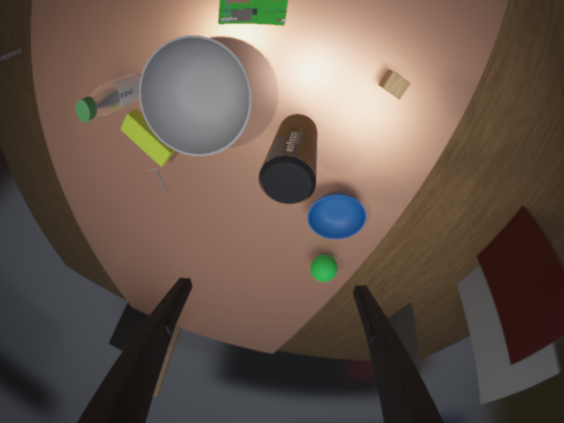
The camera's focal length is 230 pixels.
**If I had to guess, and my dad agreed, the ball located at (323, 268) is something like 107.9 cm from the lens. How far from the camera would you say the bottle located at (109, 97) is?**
20 cm.

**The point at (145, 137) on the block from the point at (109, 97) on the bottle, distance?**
11.1 cm.

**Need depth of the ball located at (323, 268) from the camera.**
42.5 cm.

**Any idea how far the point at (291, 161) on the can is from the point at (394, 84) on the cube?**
16.5 cm.

